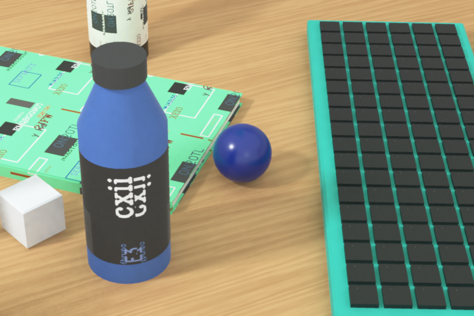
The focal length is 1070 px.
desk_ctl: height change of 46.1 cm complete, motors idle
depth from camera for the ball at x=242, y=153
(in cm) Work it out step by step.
Real size: about 3.9 cm
Edges: (212, 152), (271, 152)
Size in the image = 271 - 212 = 59 px
Distance = focal length * real size / size in the image = 1070 * 3.9 / 59 = 70.7 cm
